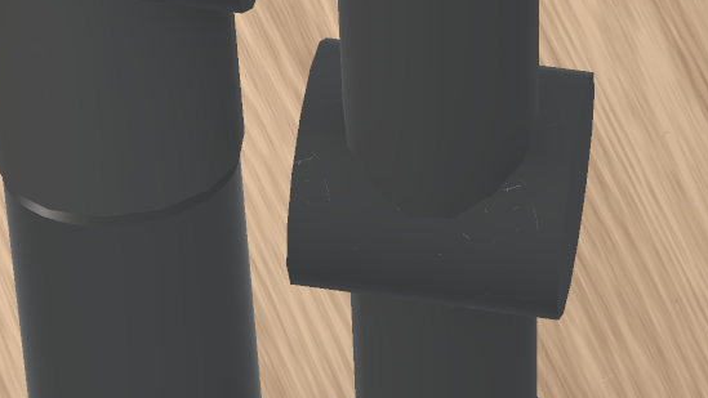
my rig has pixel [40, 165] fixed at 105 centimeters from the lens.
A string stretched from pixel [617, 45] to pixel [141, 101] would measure 63 centimeters.
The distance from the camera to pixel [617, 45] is 165 centimeters.
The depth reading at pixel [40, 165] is 105 centimeters.
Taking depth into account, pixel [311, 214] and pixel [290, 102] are 27 centimeters apart.
